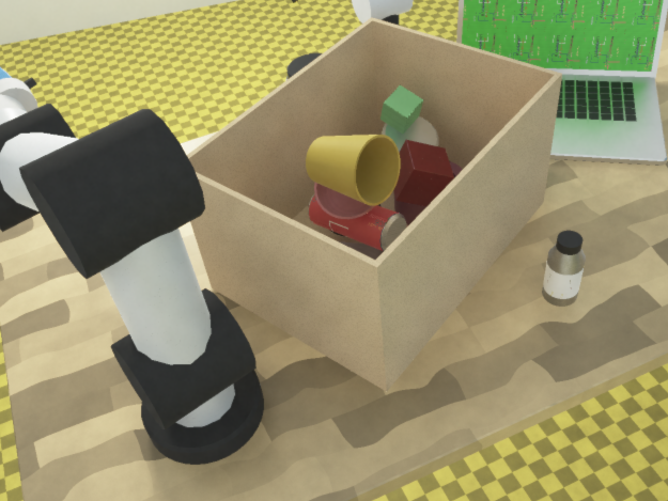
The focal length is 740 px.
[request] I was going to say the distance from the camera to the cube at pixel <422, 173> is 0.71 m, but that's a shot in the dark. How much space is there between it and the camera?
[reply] 0.973 m.
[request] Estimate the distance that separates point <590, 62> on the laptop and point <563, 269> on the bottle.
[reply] Somewhere around 0.536 m.
